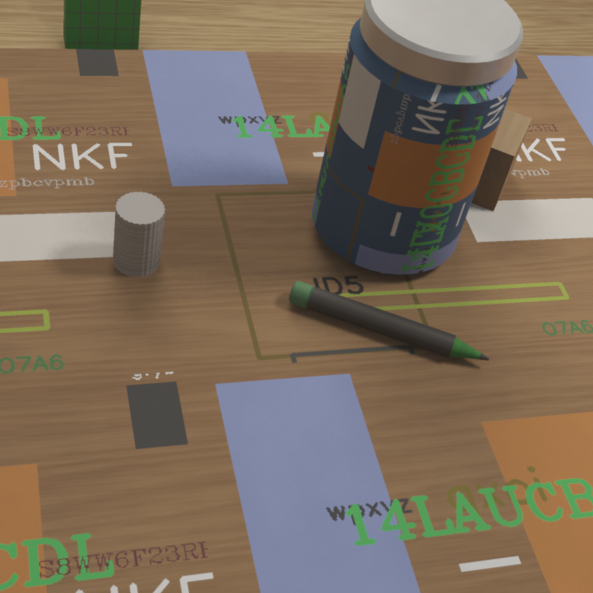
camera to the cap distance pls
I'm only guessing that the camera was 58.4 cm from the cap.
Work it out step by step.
Physical span ≈ 3.8 cm
Edge pixels: (134, 276), (141, 191)
Apparent span = √((141 - 134)² + (276 - 191)²) = 85 px
Focal length ≈ 1090 px
Depth = focal length · physical span / apparent span = 1090 · 3.8 / 85 = 48.7 cm
